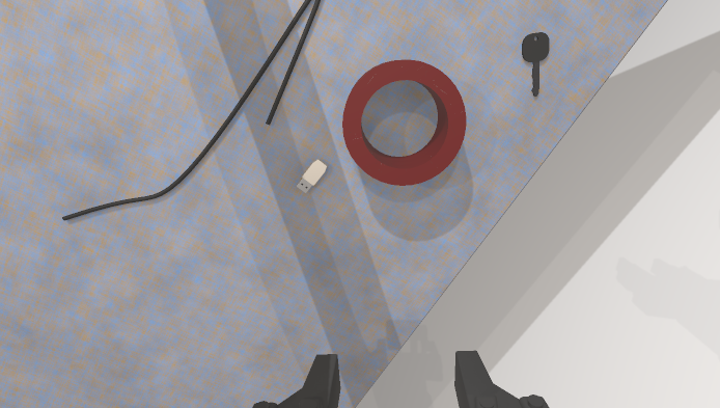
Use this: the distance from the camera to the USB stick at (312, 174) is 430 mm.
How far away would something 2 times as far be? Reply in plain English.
That would be 860 mm.
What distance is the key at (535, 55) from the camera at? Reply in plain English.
389 mm.
